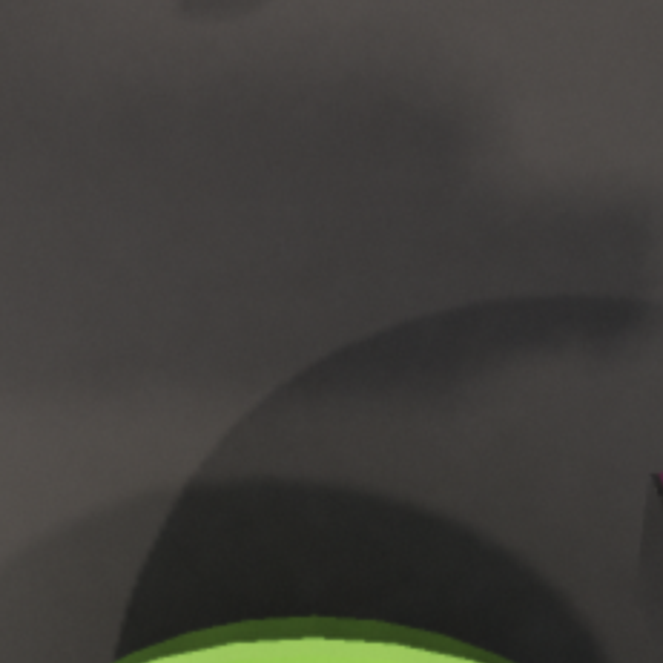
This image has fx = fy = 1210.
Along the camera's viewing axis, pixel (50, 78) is 165 mm out.
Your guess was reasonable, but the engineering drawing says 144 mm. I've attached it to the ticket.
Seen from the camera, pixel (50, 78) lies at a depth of 144 mm.
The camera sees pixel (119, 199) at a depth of 152 mm.
